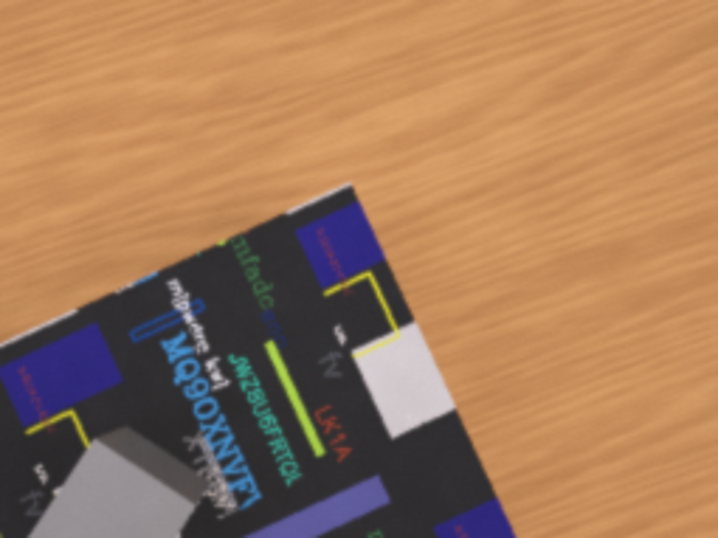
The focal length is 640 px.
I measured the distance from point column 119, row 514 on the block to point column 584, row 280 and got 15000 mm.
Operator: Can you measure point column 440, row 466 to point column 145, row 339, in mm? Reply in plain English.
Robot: It comes to 88 mm.
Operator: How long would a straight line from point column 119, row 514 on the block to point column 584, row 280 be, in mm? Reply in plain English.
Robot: It looks closer to 159 mm, so I'd double-check that 15000 mm.
